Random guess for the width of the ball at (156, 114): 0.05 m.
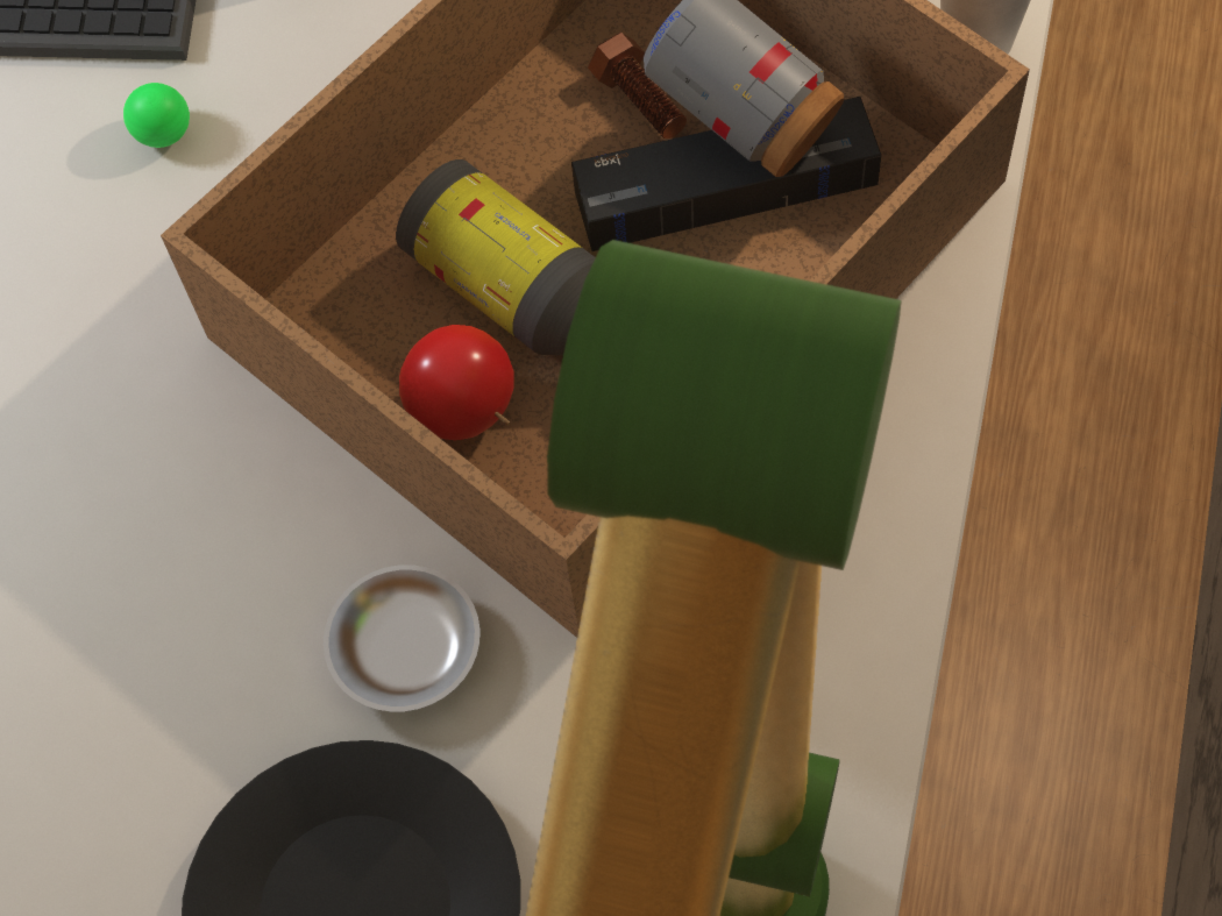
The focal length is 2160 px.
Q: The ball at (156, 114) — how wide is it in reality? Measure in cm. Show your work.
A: Distance from the camera ≈ 132.9 cm
Opposite edges: (123, 115), (189, 115)
Span in the image = 189 − 123 = 66 px
Actual span = distance from the camera × span in the image ÷ focal length = 132.9 × 66 ÷ 2160 = 4.1 cm
